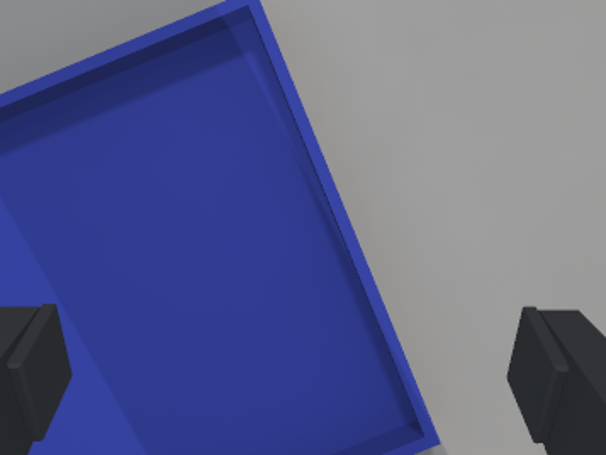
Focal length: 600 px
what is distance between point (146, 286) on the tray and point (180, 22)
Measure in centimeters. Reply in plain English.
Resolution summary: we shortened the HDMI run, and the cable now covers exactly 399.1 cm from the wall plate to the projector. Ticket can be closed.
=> Straight-line distance, point (146, 286) on the tray to point (180, 22): 9.8 cm.
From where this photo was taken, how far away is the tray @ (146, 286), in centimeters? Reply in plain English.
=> The tray @ (146, 286) is at a depth of 23.2 cm.
